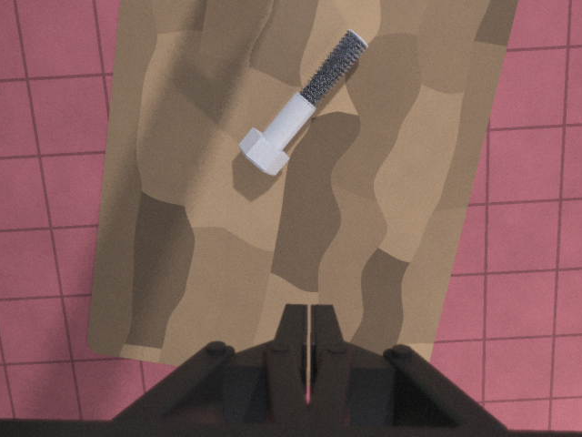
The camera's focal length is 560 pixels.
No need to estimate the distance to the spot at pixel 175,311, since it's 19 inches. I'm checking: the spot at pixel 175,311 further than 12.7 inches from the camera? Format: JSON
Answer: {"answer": true}
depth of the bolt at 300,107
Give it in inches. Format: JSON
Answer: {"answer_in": 16.4}
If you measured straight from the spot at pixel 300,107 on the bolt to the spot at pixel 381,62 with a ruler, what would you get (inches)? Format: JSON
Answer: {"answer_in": 3}
